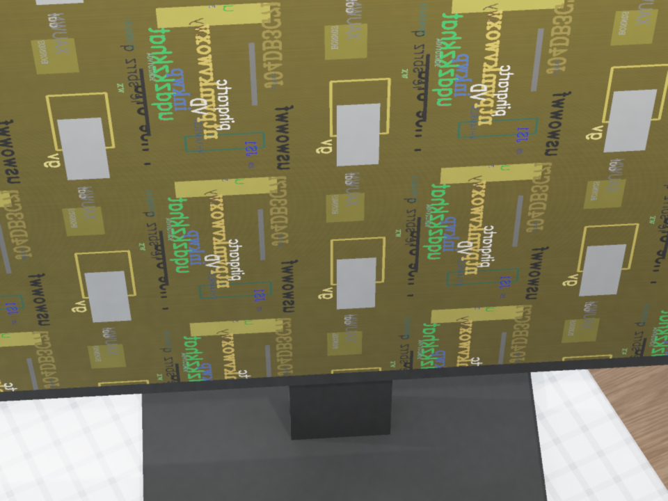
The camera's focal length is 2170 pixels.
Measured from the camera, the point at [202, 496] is 118.1 cm away.
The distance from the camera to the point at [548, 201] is 100.5 cm.
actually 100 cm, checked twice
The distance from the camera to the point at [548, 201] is 100 cm.
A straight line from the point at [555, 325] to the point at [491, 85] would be 20.4 cm long.
